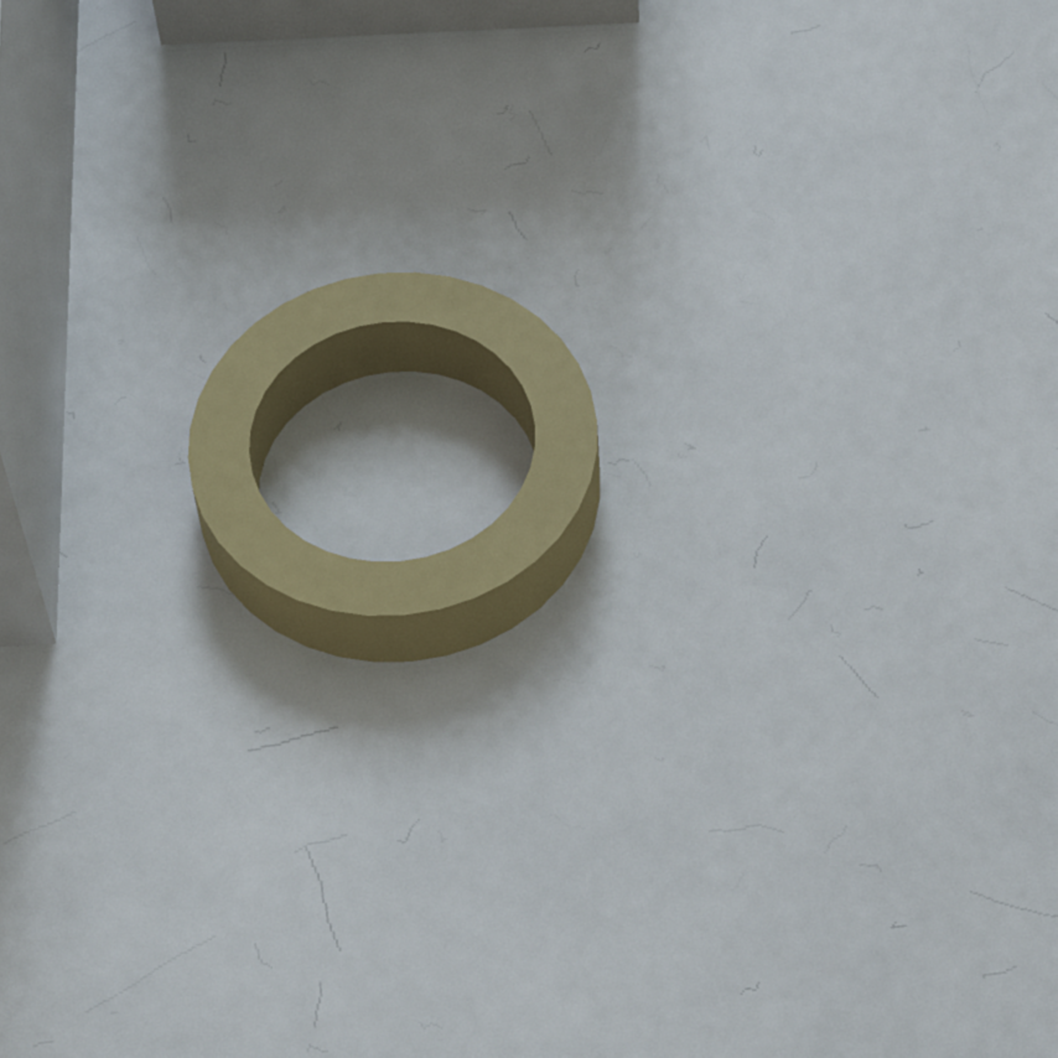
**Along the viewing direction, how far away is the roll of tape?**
1065 mm

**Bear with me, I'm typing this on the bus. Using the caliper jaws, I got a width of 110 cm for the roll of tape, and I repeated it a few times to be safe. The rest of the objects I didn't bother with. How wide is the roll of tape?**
That 110 cm doesn't fit this picture. I'd estimate 107 mm.

